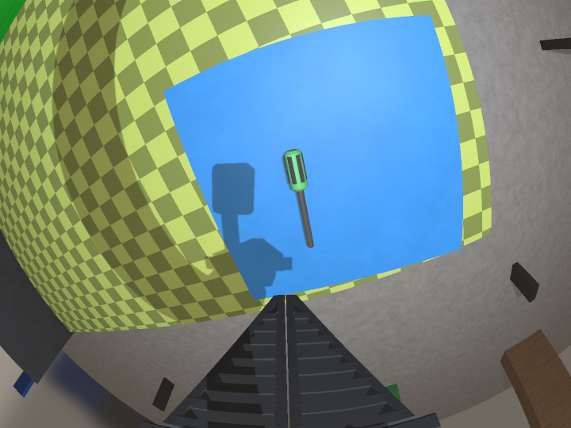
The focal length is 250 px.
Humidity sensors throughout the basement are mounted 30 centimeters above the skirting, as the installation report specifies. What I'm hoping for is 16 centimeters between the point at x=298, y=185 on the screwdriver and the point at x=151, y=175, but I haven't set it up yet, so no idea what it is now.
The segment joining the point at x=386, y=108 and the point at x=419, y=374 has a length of 238.4 centimeters.
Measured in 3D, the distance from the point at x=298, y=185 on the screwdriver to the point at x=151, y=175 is 20.3 centimeters.
